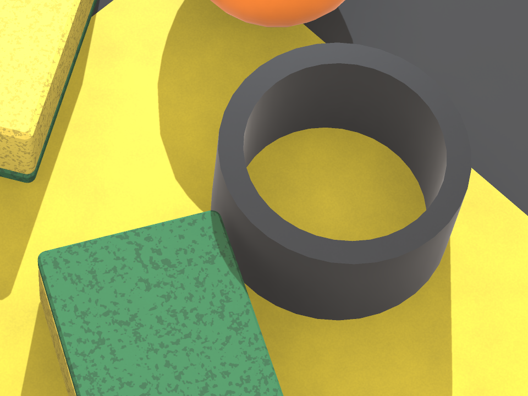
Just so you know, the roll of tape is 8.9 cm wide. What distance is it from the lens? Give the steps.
Real size = 8.9 cm (from the question)
Edge pixels: (217, 153), (459, 209)
Apparent size = sqrt((459 - 217)^2 + (209 - 153)^2) = 248 px
Focal length ≈ 1870 px
Depth = focal length * real size / apparent size = 1870 * 8.9 / 248 = 67.1 cm
